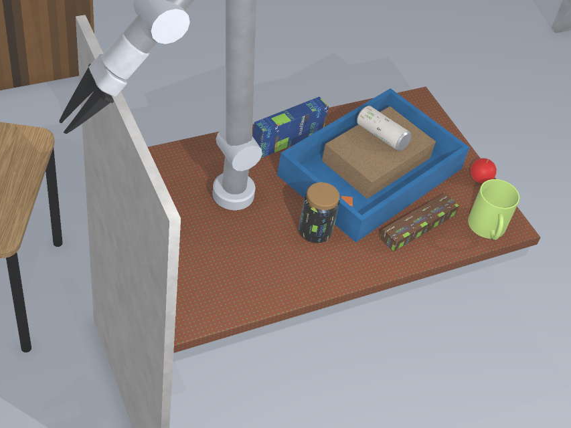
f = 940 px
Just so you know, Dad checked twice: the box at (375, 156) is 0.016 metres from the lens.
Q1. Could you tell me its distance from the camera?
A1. 0.016 metres can't be right. It looks like about 2.2 metres.

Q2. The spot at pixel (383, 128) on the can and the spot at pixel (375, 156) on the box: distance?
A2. roughly 0.07 metres

